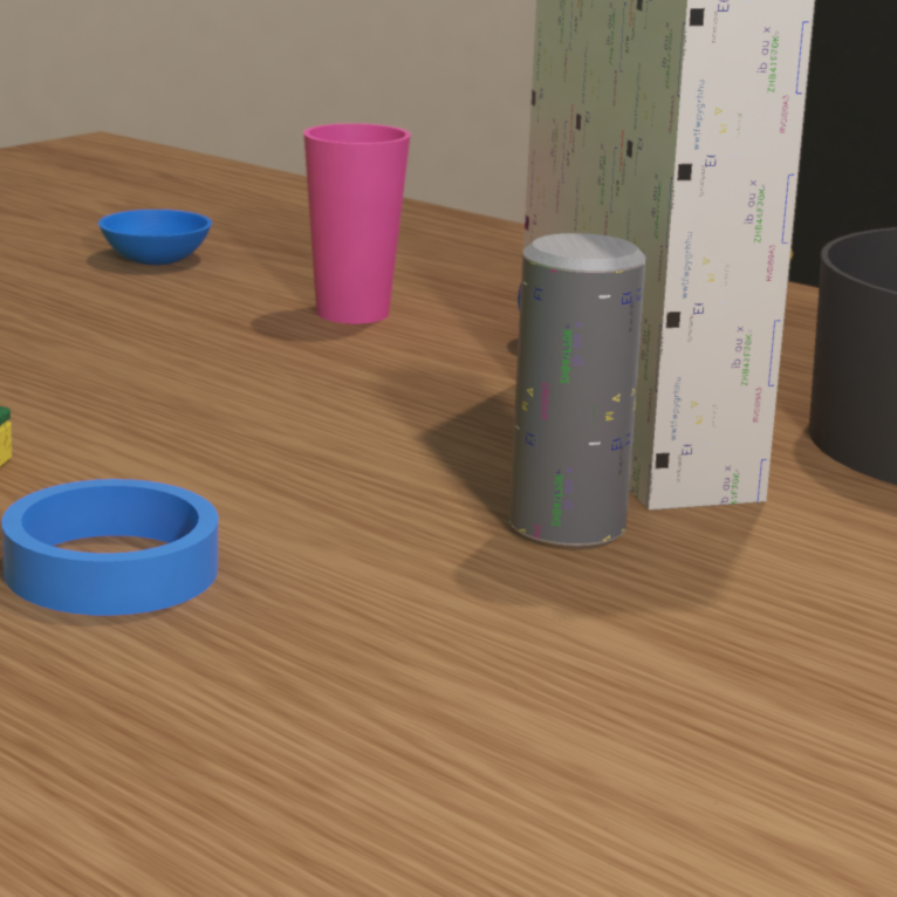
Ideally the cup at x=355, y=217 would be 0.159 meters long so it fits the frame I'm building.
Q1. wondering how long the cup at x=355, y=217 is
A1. It's 0.126 meters long.

